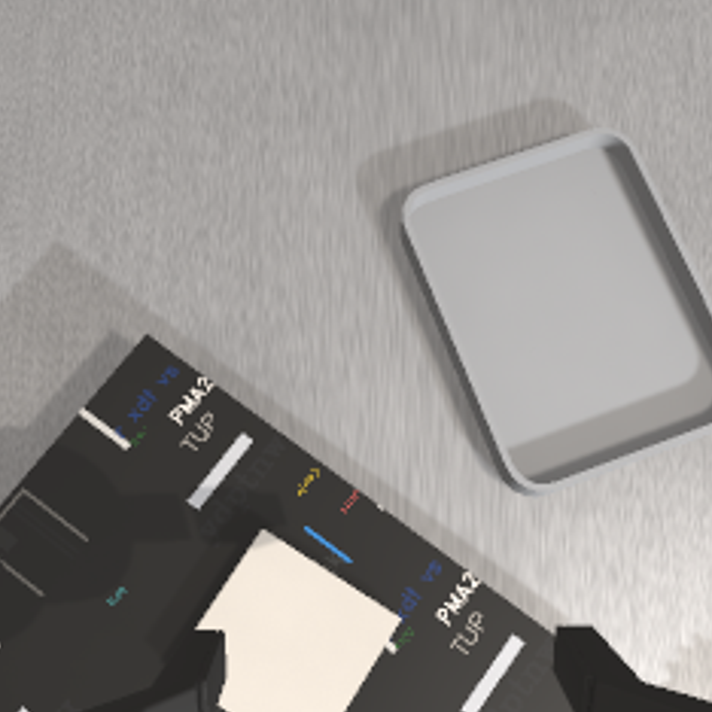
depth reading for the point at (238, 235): 291 millimetres
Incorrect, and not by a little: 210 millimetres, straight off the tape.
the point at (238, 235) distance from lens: 210 millimetres
